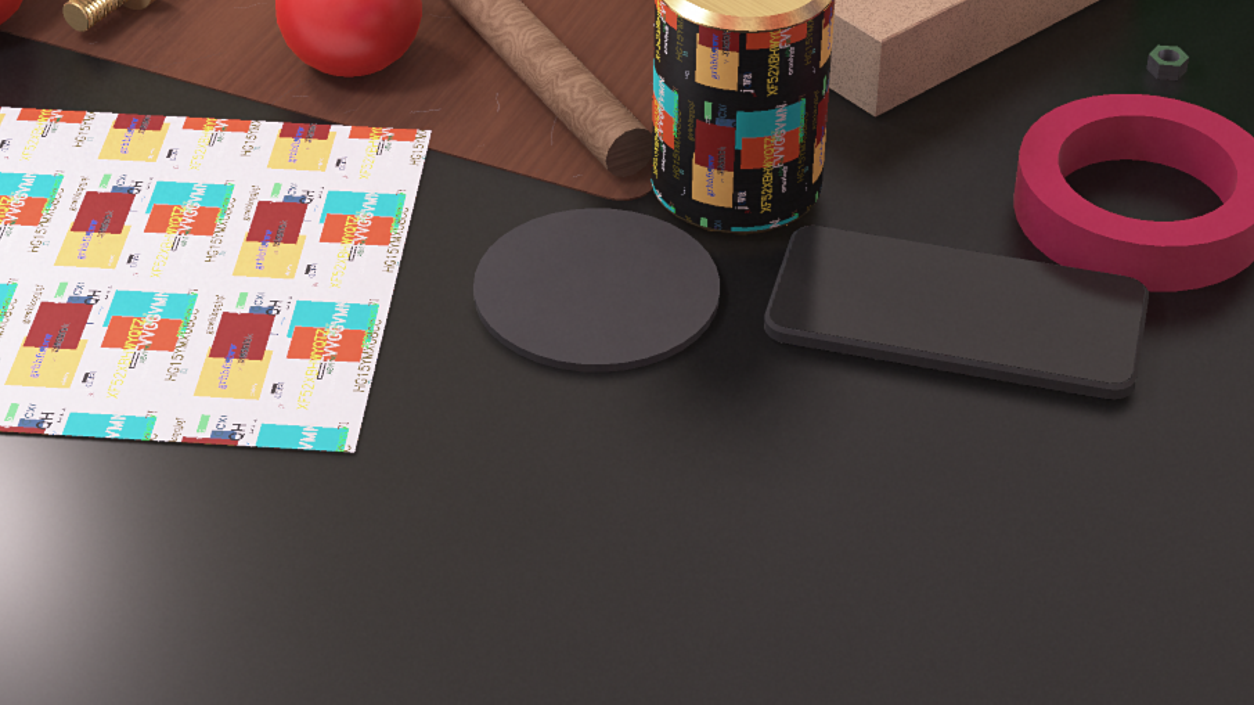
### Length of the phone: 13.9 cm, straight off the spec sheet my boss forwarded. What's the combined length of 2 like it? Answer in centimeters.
27.8 cm

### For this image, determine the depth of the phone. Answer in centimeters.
96.3 cm

